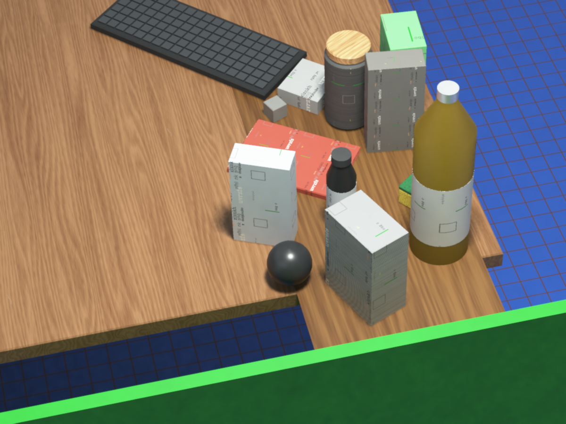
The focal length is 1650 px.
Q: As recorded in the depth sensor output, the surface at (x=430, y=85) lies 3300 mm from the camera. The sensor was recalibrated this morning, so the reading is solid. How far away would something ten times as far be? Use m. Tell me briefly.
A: That would be 33 m.
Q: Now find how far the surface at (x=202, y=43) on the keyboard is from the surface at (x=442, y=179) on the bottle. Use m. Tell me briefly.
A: 0.53 m
